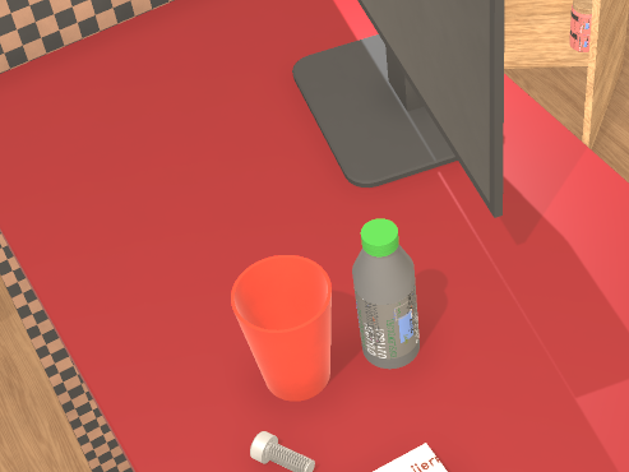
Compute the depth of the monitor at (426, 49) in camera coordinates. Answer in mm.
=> Approximately 1091 mm.
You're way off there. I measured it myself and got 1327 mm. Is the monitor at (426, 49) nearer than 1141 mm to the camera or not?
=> No.
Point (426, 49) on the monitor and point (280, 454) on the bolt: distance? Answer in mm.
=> Approximately 469 mm.
